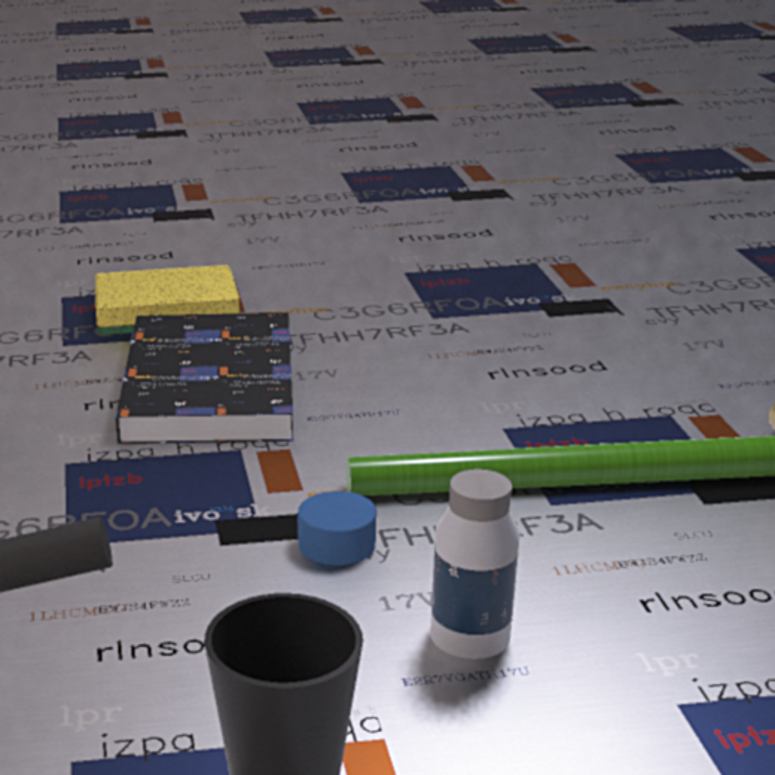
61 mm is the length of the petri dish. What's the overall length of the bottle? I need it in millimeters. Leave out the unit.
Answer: 99
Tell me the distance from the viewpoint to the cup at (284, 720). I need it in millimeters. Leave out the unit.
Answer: 568
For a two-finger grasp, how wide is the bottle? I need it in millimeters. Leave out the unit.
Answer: 41
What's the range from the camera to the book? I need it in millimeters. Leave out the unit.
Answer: 965
